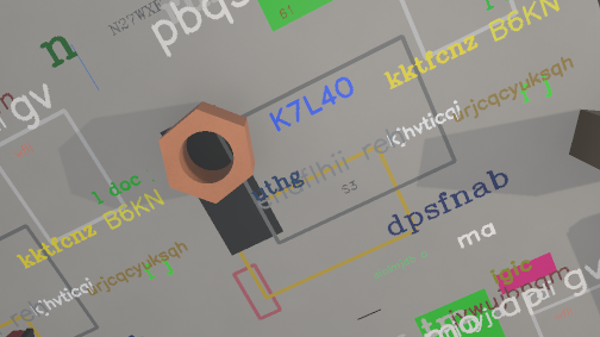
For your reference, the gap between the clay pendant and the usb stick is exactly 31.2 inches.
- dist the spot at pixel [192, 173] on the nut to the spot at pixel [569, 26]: 7.3 inches
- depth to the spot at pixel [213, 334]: 11.3 inches
